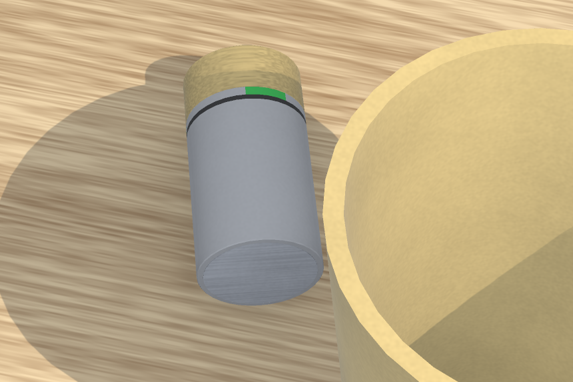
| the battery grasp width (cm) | 2.5 |
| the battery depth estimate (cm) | 32.8 |
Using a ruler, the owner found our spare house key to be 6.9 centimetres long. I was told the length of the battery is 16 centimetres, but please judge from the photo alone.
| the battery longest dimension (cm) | 5.5 |
